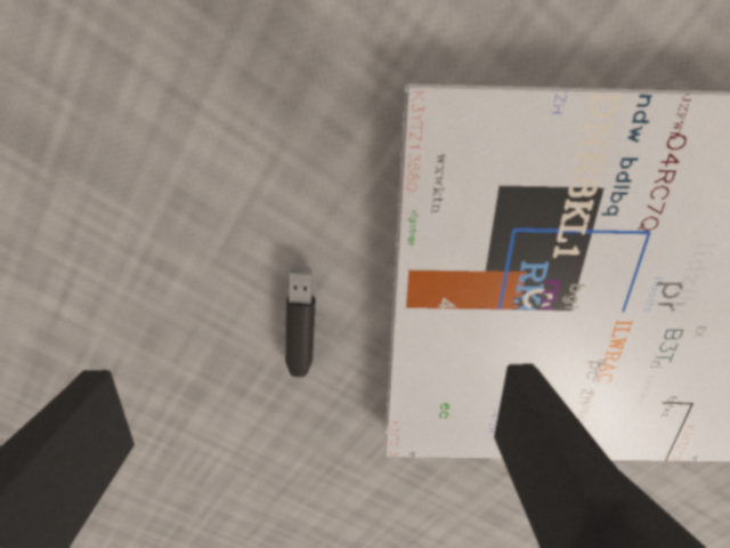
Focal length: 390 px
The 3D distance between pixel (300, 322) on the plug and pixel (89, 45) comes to 112 mm.
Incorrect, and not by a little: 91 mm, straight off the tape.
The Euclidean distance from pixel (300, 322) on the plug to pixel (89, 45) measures 91 mm.
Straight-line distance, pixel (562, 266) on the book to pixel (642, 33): 61 mm.
